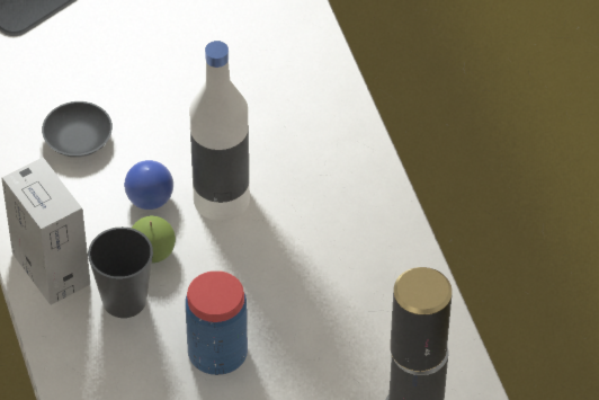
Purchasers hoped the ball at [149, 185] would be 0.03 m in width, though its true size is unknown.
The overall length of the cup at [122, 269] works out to 0.12 m.
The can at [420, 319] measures 0.06 m across.
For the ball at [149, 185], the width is 0.06 m.
